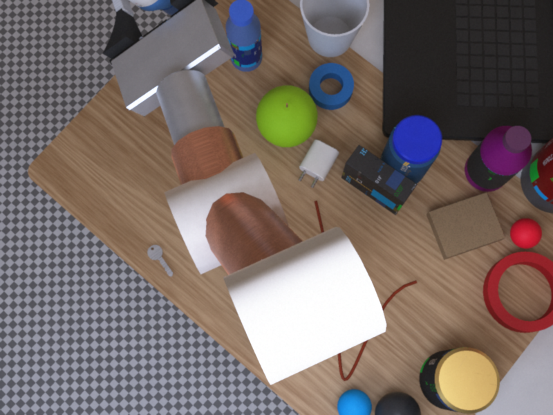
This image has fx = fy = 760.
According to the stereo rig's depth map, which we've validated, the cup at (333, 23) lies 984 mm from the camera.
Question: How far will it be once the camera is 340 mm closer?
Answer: 644 mm.

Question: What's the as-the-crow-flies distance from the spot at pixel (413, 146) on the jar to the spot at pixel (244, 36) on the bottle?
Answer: 234 mm.

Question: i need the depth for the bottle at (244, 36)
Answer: 881 mm.

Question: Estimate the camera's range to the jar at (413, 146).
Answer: 832 mm.

